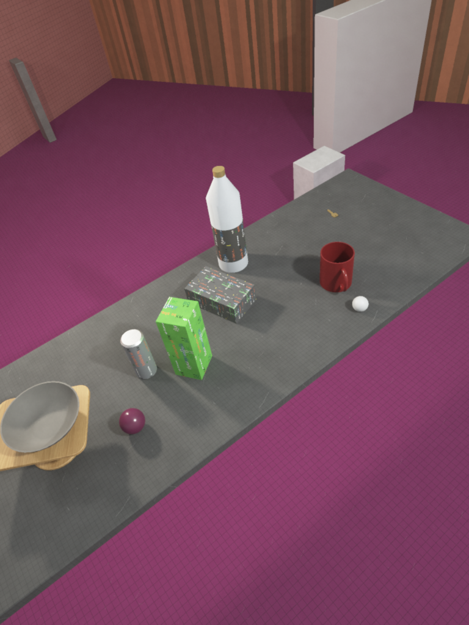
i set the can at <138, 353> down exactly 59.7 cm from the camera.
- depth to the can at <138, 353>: 59.7 cm
